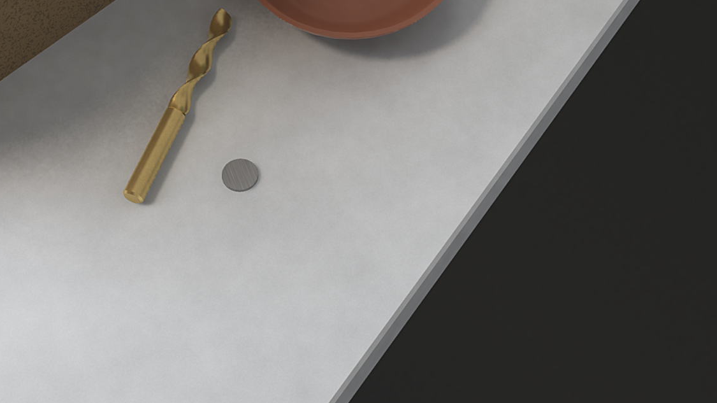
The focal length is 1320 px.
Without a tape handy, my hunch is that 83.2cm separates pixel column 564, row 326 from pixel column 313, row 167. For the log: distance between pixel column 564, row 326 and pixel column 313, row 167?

About 97.1cm.

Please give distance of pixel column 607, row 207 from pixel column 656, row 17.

About 30.8cm.

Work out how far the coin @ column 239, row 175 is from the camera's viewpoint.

About 66.5cm.

